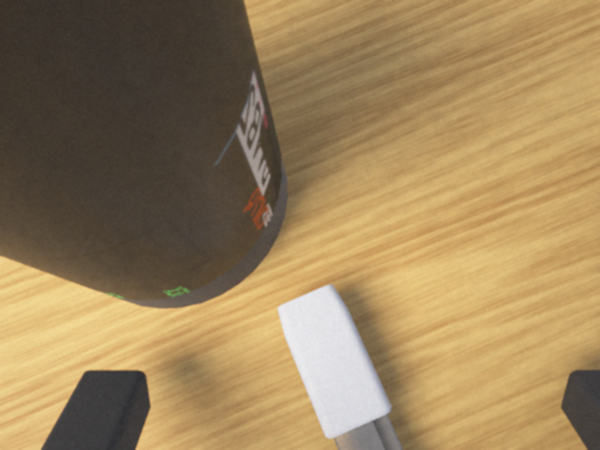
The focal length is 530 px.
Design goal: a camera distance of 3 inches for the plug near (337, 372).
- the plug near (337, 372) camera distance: 4 inches
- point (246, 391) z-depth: 5 inches
